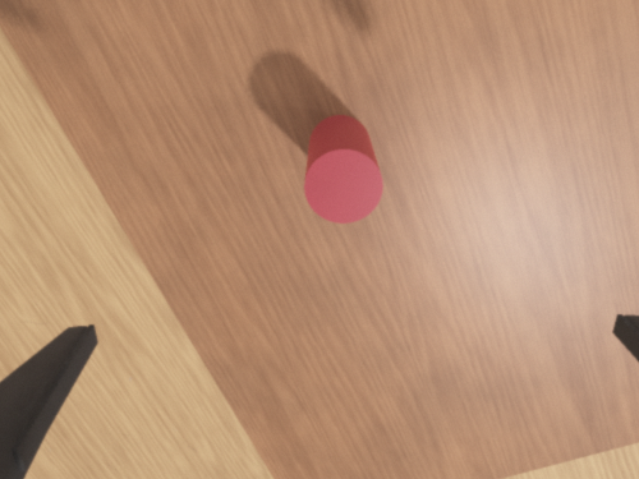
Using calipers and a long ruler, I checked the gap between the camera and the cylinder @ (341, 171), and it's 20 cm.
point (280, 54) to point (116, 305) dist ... 17.3 cm.
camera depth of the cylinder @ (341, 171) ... 20 cm.
